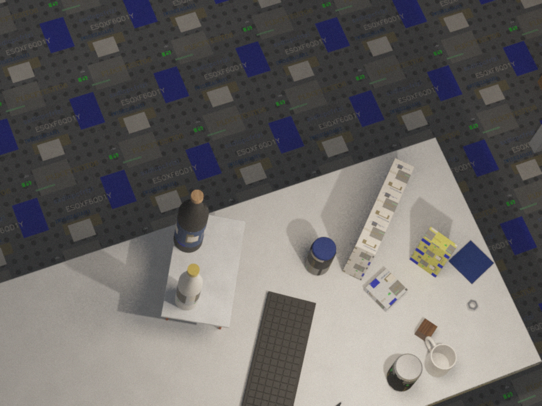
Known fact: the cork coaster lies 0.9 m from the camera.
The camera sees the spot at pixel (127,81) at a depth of 5.21 m.
